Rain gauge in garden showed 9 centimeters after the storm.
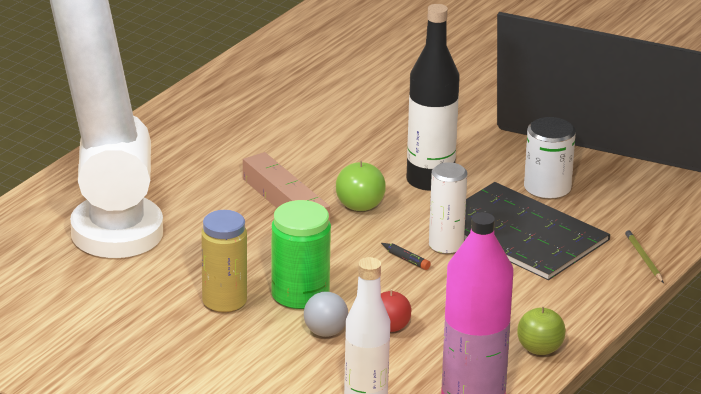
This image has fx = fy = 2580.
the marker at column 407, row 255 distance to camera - 385 centimeters
